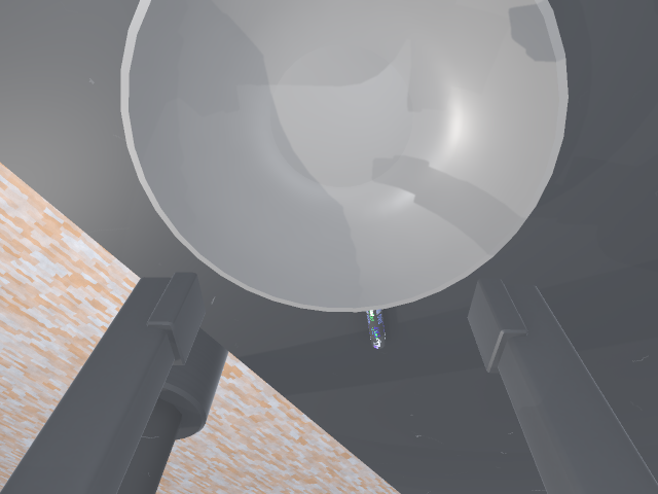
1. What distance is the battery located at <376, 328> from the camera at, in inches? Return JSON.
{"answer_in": 10.6}
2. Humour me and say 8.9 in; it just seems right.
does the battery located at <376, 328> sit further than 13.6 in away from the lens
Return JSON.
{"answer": false}
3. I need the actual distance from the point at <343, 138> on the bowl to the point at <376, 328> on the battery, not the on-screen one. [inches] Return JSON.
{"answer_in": 5.2}
